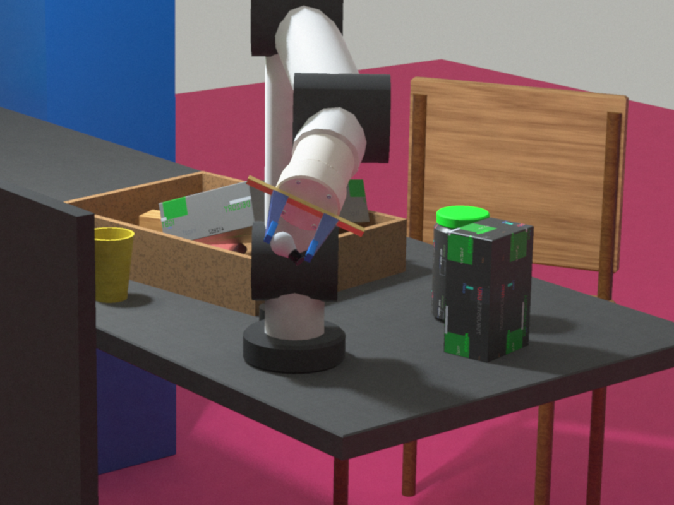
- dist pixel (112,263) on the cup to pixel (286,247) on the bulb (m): 0.7
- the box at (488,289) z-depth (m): 2.44
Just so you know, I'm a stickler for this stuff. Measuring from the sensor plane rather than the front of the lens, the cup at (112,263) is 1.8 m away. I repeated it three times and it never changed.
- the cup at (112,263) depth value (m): 1.8
